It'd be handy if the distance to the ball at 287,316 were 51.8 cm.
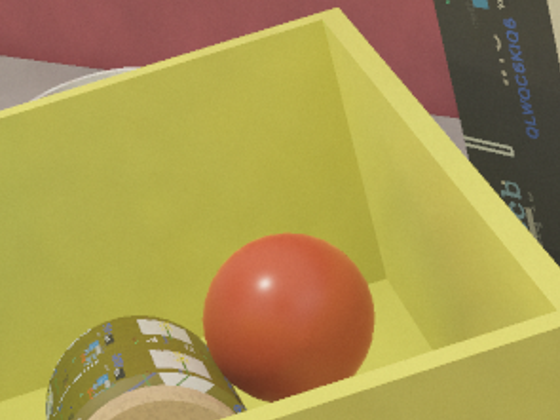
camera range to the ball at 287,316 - 63.2 cm
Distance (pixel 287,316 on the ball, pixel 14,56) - 65.4 cm
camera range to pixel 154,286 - 81.6 cm
